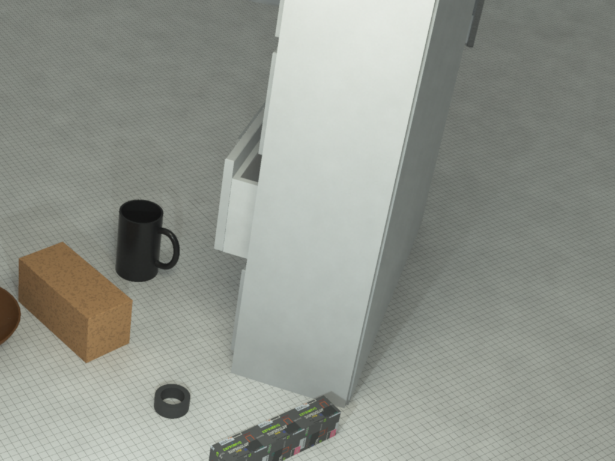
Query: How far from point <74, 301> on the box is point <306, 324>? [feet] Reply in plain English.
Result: I get 1 foot.
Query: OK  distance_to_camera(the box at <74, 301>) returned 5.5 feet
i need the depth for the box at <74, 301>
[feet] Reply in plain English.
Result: Based on your figure, 5.5 feet.
